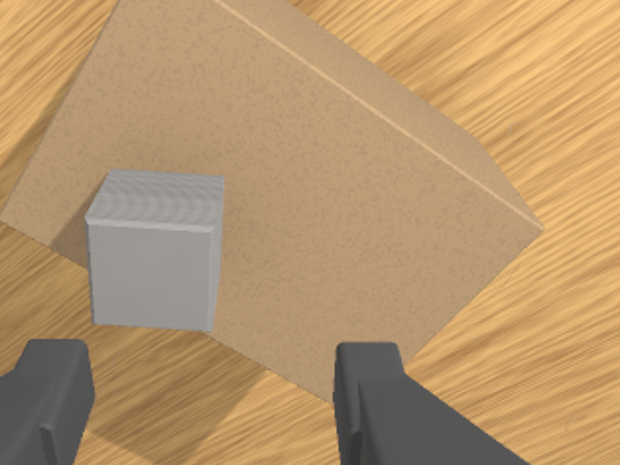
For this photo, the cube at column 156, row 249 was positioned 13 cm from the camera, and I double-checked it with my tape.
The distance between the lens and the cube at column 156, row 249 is 13 cm.
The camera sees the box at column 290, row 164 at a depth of 15 cm.
